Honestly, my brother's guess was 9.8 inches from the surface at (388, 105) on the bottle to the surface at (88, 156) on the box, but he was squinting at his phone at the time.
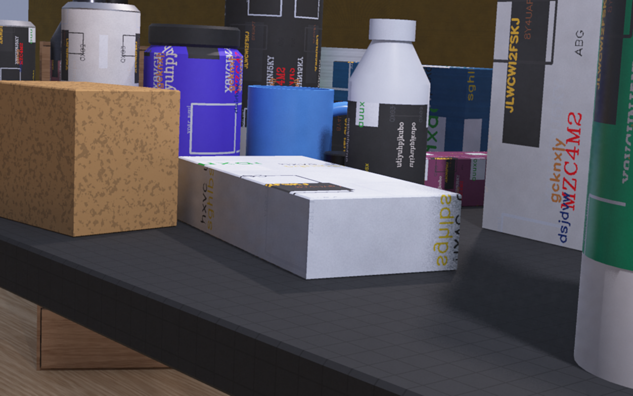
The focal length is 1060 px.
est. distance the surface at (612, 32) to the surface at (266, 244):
9.3 inches
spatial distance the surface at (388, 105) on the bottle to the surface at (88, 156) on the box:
7.6 inches
